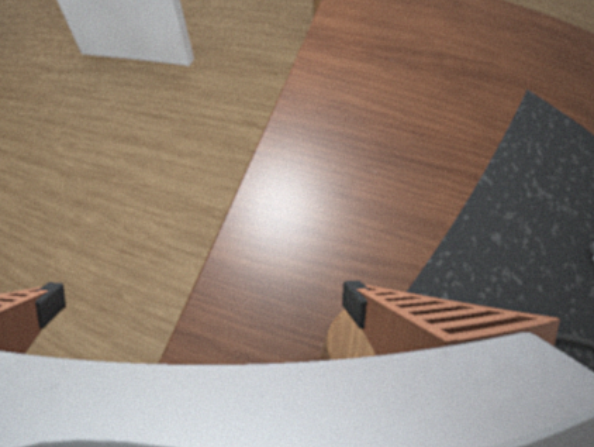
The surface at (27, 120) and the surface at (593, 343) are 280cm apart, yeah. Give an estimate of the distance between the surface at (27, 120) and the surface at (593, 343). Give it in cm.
280cm.
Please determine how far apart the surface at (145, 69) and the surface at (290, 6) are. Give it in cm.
114.8cm.
